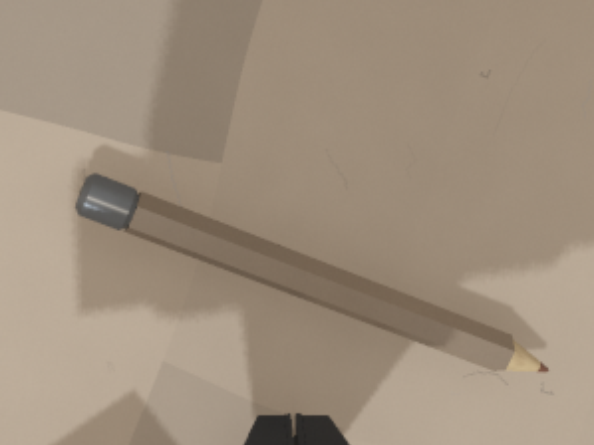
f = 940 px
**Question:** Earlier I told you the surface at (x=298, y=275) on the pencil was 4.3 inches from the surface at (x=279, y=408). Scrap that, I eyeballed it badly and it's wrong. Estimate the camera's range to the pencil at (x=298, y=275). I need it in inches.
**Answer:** Relative to the camera, the pencil at (x=298, y=275) sits at a depth of 6.3 inches.

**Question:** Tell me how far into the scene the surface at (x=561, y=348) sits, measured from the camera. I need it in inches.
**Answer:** In camera coordinates, the surface at (x=561, y=348) has a depth of 7.1 inches.

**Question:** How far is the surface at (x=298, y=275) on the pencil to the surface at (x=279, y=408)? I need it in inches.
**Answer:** Measured point to point, the surface at (x=298, y=275) on the pencil and the surface at (x=279, y=408) are 1.1 inches apart.

